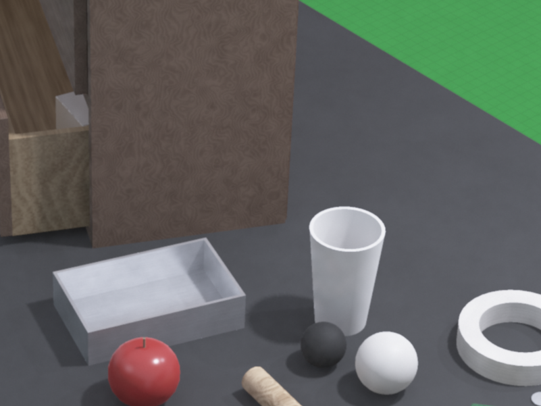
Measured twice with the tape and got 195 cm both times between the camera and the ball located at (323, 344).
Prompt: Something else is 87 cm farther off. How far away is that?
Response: 282 cm

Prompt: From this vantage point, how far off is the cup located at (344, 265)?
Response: 196 cm

